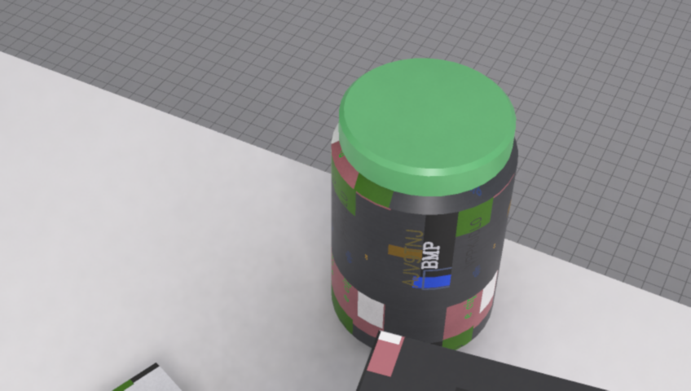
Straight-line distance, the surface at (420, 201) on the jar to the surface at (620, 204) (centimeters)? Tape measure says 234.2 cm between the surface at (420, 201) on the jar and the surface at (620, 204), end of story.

A string stretched from the surface at (420, 201) on the jar to the surface at (620, 204) would measure 234.2 cm.

